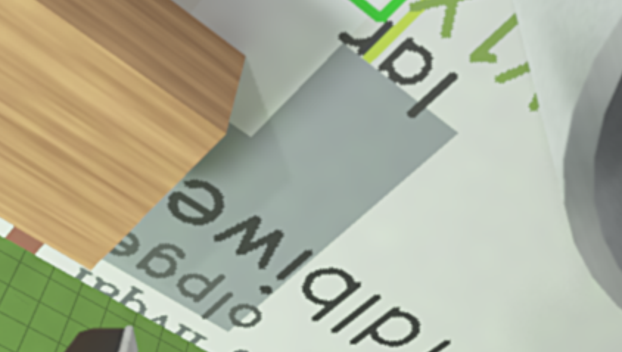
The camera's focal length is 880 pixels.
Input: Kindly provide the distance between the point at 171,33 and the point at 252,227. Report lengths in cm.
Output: 5.9cm
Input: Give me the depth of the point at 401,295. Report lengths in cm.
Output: 21.9cm
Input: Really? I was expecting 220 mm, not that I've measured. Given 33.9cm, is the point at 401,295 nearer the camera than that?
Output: Yes
